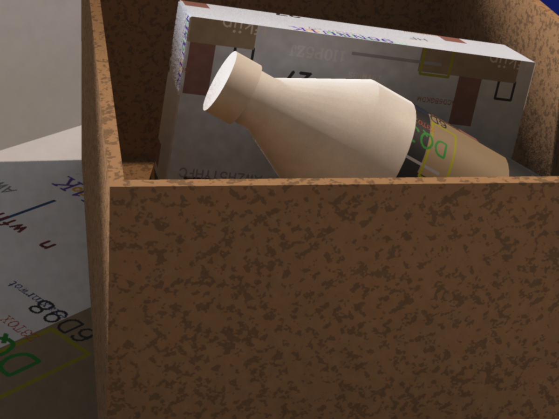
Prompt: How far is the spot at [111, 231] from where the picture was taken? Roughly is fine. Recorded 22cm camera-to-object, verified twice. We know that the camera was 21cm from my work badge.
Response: 22cm

